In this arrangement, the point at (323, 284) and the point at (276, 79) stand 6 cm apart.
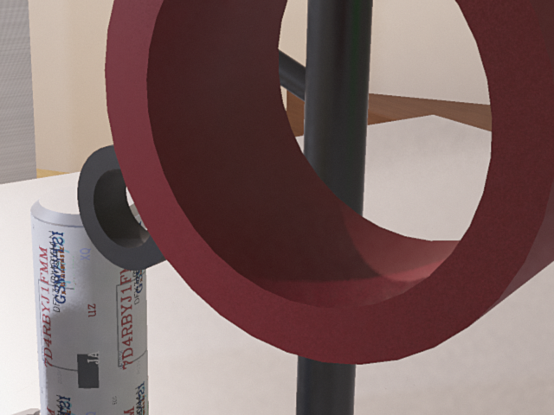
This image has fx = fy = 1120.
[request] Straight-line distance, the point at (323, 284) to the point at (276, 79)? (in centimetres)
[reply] It comes to 6 cm.
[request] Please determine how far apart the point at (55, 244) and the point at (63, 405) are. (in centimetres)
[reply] I get 8.1 cm.
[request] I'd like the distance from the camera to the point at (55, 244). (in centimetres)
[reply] 50.1 cm.
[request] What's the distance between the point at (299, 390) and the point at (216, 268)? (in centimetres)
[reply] It comes to 17.3 cm.
